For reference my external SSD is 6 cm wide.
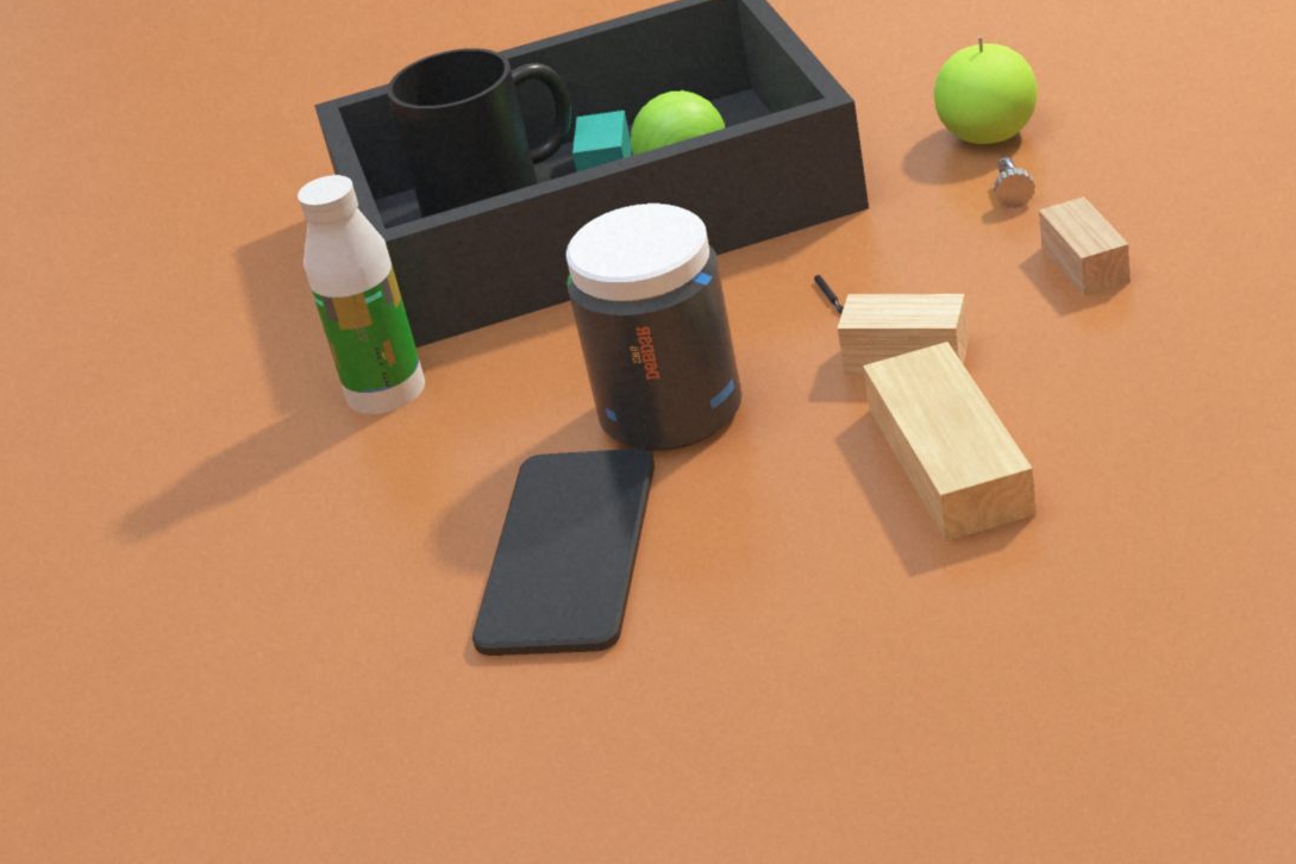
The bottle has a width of 4.5 cm.
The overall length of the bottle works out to 14 cm.
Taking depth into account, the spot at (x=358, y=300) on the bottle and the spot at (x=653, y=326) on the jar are 18.4 cm apart.
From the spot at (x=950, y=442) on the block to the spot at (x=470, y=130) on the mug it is 40.3 cm.
